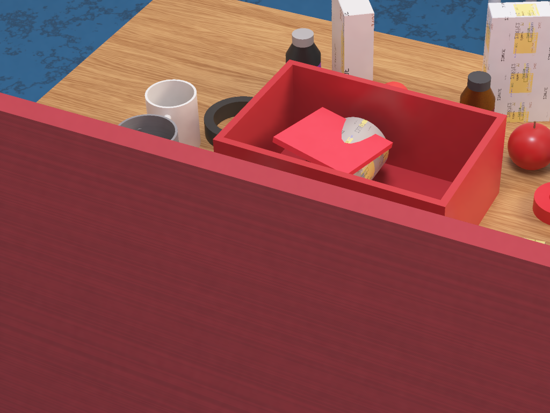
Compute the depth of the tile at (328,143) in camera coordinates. 1548 mm
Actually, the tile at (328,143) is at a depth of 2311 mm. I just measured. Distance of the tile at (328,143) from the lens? 2311 mm
